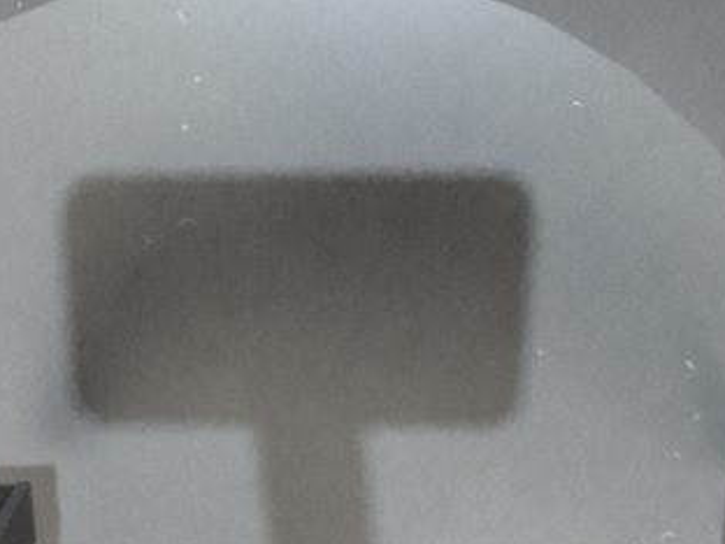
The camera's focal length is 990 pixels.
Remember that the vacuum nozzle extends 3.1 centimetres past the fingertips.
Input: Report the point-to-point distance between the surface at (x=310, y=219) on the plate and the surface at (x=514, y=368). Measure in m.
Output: roughly 0.034 m
